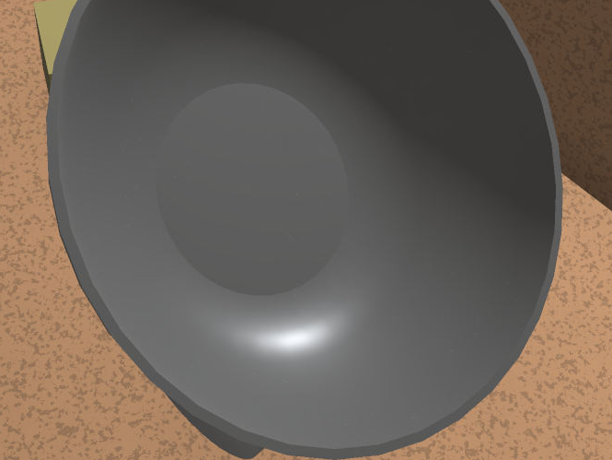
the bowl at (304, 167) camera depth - 41.1 cm
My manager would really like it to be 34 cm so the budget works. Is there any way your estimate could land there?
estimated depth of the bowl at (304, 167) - 41.1 cm
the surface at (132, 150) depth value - 38 cm
